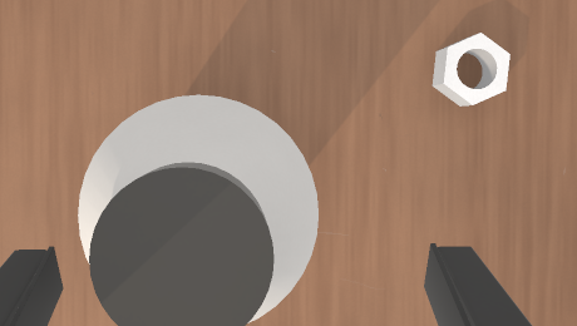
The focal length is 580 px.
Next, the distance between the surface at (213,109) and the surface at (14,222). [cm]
15
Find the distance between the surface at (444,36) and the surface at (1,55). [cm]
18.8
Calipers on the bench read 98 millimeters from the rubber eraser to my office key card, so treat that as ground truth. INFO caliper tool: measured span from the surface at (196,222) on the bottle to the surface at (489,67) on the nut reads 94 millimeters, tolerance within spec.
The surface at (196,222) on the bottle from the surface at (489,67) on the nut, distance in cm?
9.4
